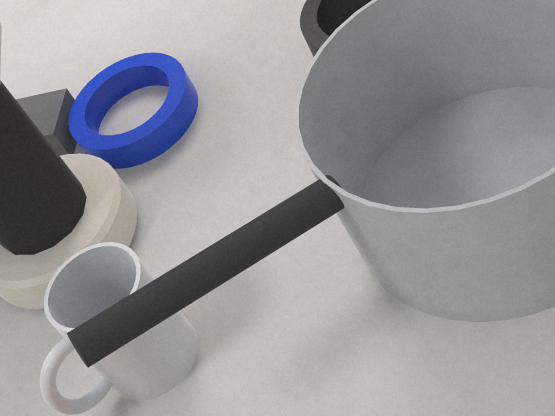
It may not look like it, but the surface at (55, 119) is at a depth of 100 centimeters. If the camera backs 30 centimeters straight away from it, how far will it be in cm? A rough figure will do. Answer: 130 centimeters
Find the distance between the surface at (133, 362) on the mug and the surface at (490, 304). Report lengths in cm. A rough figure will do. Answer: 25 centimeters
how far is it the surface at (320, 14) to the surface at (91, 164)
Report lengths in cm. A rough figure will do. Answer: 23 centimeters
